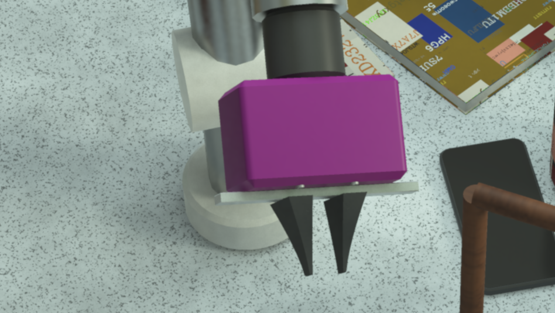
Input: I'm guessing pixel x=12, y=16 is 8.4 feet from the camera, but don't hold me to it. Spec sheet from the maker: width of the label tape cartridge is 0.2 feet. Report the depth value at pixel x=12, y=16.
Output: 6 feet
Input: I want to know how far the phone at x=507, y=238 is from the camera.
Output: 5.4 feet
